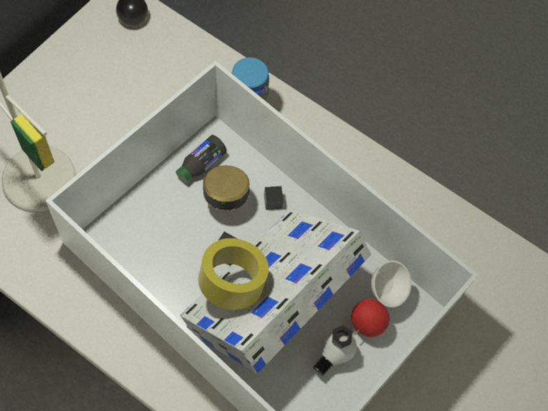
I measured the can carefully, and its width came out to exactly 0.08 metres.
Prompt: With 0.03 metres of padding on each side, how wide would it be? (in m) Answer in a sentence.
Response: That comes to 0.14 metres.

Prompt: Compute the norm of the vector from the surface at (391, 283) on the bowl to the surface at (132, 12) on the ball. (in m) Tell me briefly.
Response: 0.73 metres

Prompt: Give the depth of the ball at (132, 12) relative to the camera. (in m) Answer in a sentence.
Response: The depth is 1.59 metres.

